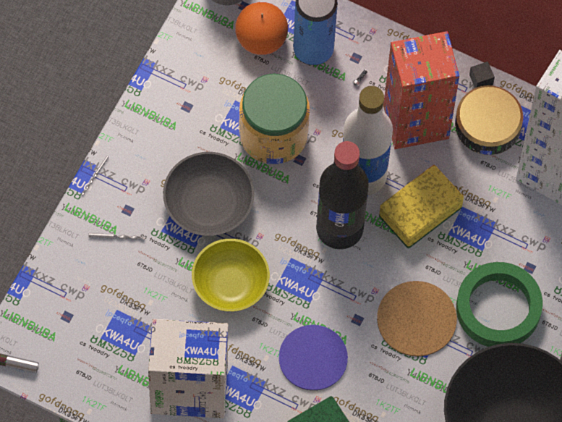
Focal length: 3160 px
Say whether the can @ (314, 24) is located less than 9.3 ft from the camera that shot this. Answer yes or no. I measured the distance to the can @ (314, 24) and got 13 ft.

No

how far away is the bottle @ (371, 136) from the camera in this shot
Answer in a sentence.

The camera is 12.7 ft from the bottle @ (371, 136).

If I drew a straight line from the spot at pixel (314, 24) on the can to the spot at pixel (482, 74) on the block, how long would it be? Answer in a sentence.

I get 0.8 ft.

